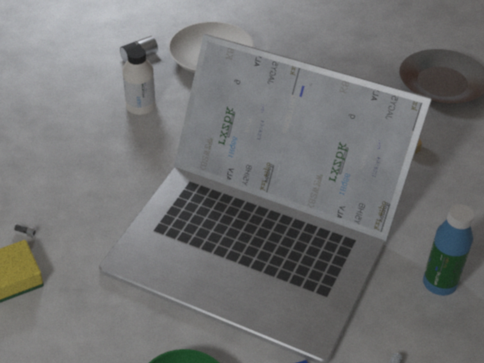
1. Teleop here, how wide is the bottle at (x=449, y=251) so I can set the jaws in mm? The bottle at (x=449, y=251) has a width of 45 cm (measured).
That 45 cm doesn't fit this picture. I'd estimate 45 mm.
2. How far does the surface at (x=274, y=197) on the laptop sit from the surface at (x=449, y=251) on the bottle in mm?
about 275 mm
